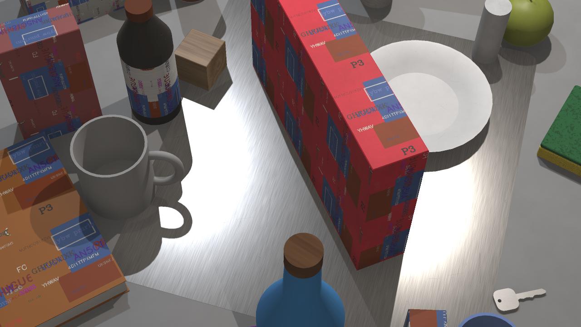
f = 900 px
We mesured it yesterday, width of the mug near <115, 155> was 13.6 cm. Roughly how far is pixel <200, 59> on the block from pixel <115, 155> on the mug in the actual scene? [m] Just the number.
0.183
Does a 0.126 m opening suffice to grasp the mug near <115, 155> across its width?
nope
